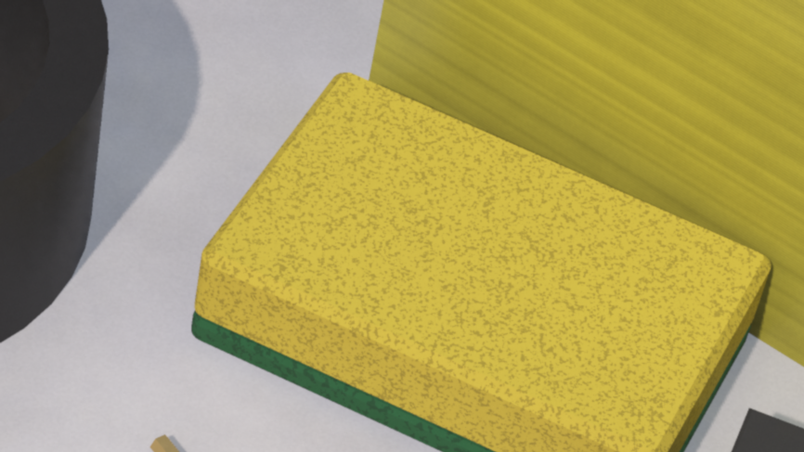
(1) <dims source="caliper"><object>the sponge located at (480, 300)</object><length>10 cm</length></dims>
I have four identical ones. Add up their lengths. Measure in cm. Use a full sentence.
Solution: That would be 40 cm.
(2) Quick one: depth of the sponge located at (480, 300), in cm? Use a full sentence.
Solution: The sponge located at (480, 300) sits 61.2 cm from the camera.
